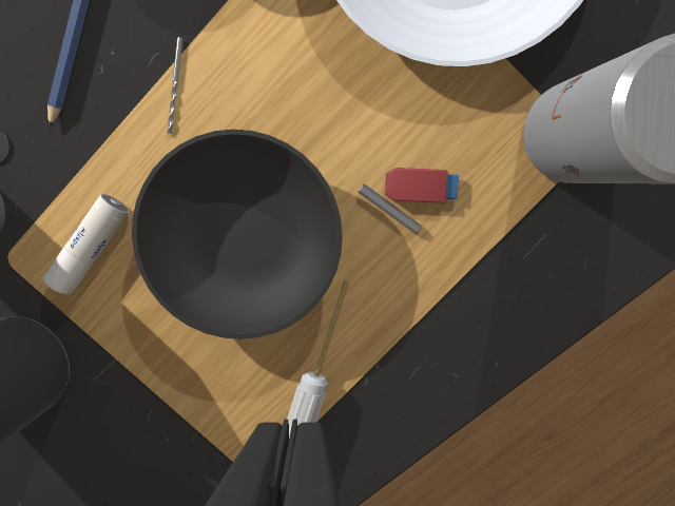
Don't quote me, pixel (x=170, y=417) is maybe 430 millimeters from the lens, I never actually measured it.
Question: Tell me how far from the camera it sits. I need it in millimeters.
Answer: about 381 millimeters

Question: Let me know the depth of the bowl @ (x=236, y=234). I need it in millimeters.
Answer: about 356 millimeters

